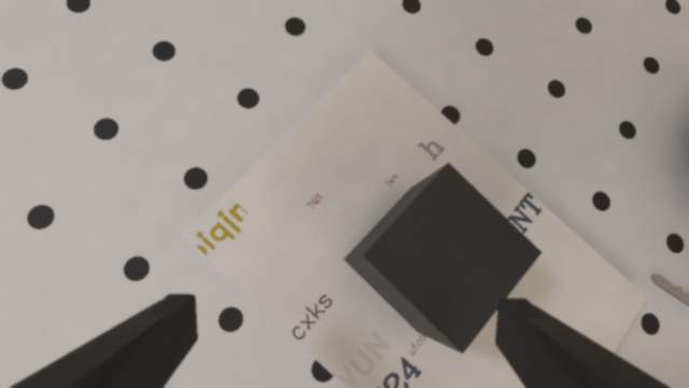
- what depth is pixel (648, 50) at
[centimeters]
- It's 25.5 centimetres away.
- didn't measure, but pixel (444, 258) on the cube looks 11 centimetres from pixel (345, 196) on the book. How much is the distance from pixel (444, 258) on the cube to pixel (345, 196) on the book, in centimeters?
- About 6.5 centimetres, straight-line.
